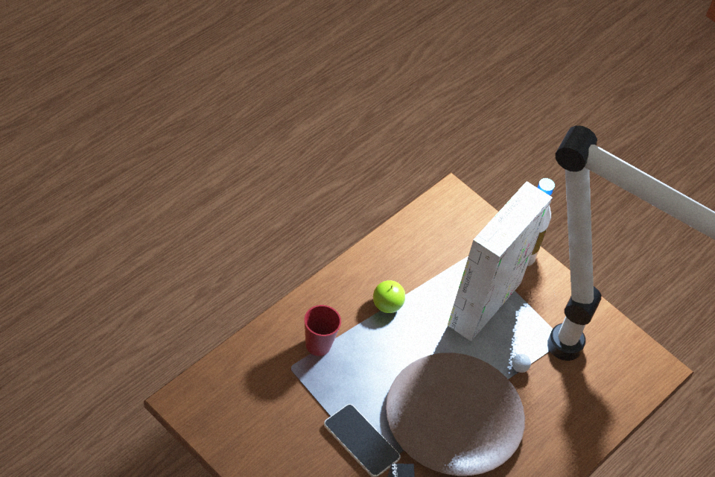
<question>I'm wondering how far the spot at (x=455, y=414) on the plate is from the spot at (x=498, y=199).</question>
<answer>4ft.</answer>
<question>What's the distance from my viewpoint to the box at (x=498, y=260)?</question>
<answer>8.3ft.</answer>
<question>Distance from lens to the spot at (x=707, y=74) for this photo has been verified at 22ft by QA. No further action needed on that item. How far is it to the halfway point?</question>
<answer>11ft.</answer>
